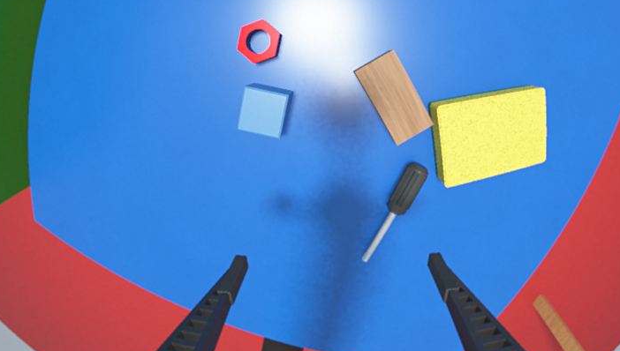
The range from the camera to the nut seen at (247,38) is 22.5 centimeters.
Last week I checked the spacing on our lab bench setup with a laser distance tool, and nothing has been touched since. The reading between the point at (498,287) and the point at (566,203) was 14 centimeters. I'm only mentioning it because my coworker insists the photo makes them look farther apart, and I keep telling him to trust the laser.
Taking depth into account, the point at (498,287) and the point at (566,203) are 14 centimeters apart.
